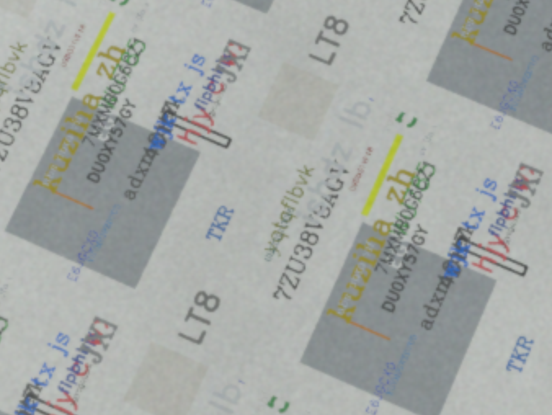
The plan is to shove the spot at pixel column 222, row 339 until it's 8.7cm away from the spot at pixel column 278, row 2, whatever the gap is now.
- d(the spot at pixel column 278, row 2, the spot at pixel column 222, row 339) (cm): 6.3
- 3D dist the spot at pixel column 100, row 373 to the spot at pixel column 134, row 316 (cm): 1.2
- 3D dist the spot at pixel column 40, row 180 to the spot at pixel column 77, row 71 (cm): 2.1
